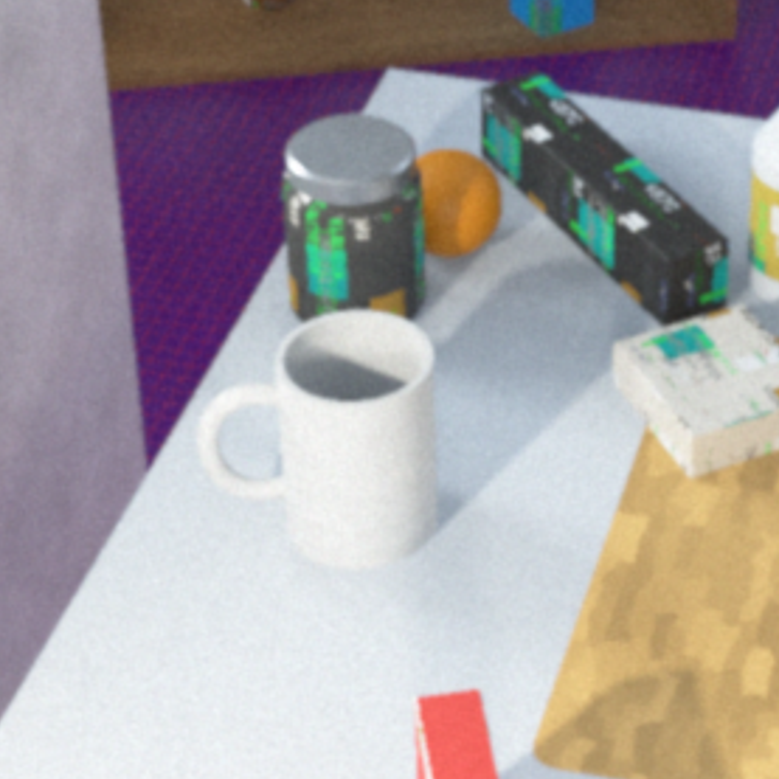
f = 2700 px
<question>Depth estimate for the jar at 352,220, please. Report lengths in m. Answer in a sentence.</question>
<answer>It's 1.3m away.</answer>
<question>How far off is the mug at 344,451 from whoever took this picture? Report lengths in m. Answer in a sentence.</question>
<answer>It's about 1.17m away.</answer>
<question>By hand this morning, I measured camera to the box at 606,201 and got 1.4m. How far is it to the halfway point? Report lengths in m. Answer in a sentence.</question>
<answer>It works out to 0.7m.</answer>
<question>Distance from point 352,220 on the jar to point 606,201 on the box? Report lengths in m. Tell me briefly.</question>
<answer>0.14m</answer>
